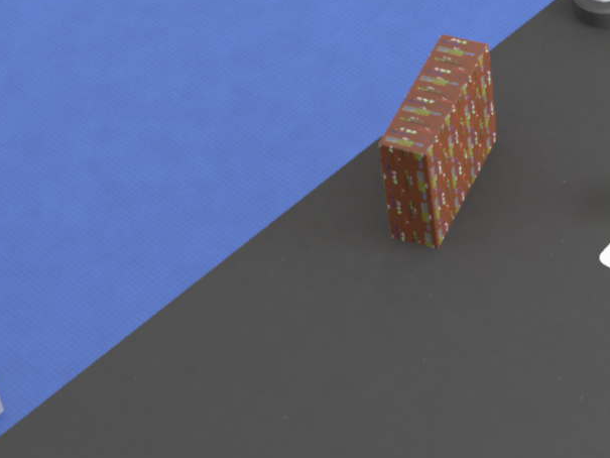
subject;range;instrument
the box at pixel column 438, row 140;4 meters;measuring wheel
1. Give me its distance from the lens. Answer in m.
4 meters
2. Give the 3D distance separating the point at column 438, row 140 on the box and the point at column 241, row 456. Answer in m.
0.63 meters
